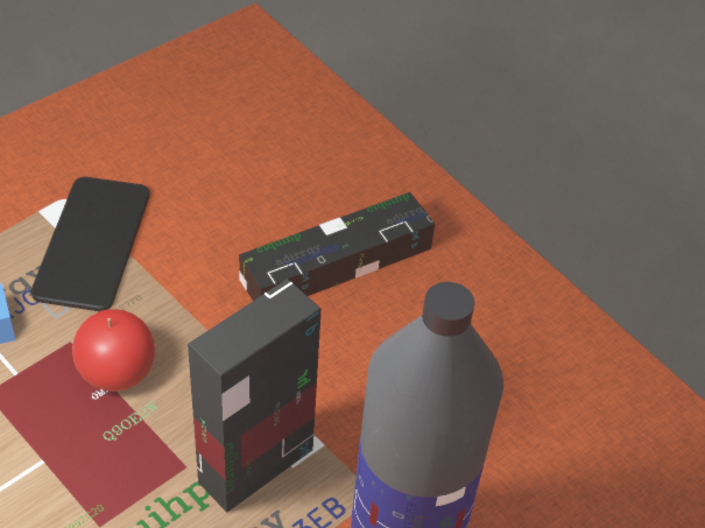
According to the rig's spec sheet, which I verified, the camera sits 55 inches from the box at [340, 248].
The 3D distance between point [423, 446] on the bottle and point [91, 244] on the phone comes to 23.5 inches.
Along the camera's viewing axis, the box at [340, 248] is 55 inches out.
